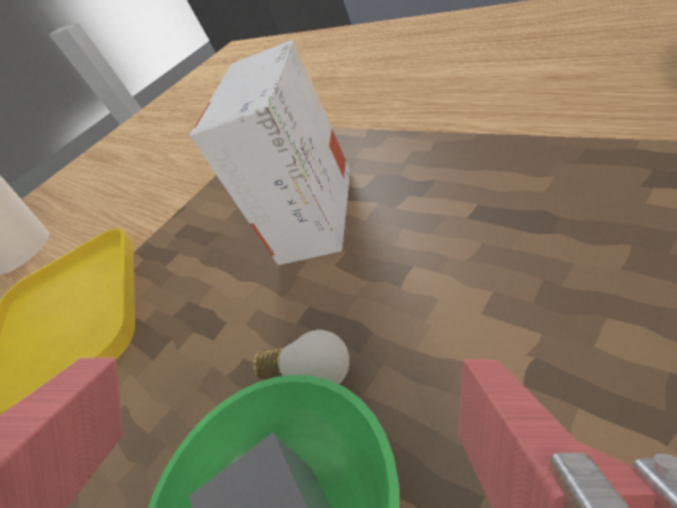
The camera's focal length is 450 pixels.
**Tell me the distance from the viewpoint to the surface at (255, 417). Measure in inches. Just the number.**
7.4

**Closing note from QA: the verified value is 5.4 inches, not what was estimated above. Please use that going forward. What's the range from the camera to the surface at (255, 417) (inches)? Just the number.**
5.4

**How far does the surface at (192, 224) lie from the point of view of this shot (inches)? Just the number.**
10.2

